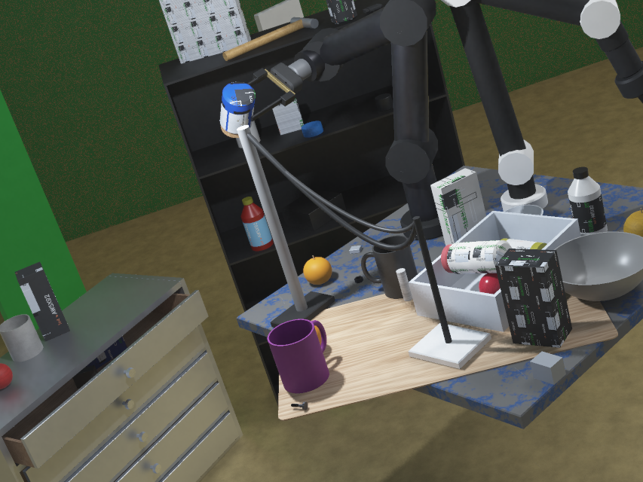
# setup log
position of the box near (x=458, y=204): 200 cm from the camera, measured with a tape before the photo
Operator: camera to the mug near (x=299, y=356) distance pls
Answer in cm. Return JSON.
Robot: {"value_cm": 173}
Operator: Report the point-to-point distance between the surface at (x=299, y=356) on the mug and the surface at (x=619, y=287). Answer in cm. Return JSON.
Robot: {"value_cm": 55}
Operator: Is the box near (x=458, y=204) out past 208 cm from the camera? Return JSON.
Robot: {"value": false}
